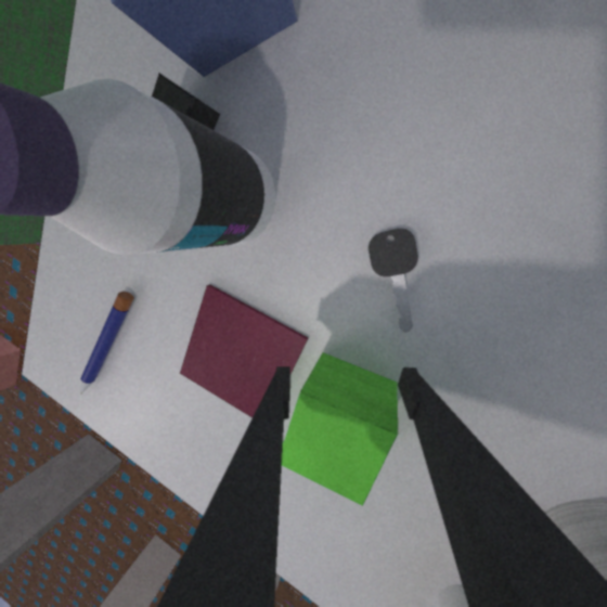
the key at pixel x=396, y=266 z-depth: 5.9 inches
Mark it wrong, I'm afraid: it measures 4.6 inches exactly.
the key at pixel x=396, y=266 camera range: 4.6 inches
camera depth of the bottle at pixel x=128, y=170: 2.5 inches
